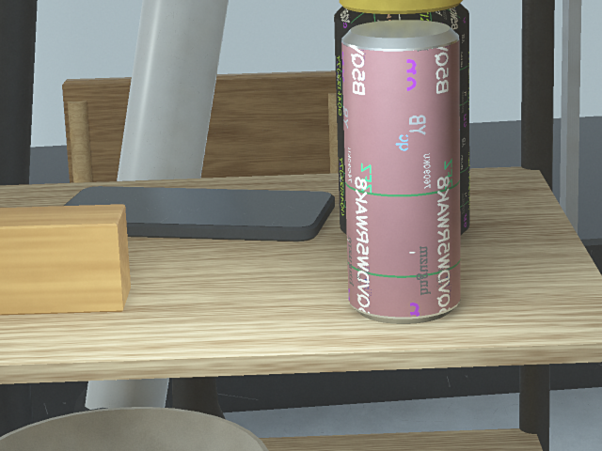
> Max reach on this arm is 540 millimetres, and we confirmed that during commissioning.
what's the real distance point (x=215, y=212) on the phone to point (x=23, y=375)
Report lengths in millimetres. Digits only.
213
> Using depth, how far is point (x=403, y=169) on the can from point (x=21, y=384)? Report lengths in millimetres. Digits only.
722
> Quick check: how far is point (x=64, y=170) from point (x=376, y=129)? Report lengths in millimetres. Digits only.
4533
